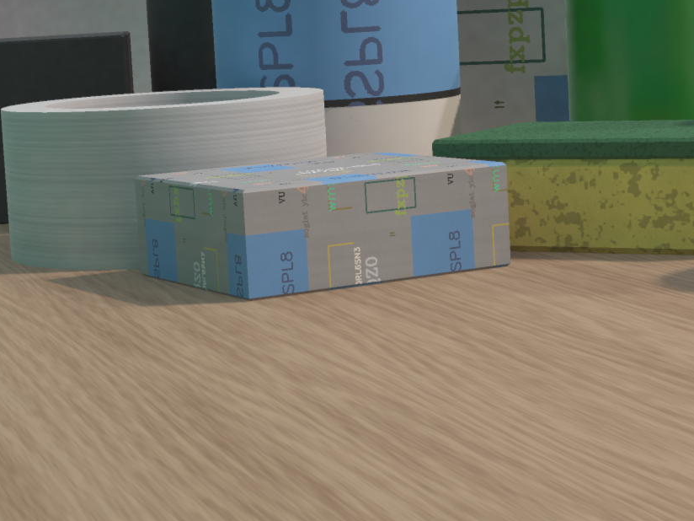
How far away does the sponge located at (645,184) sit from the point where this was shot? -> 23 inches
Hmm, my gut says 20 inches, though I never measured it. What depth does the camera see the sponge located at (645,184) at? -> 23 inches
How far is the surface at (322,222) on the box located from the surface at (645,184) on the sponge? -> 4 inches
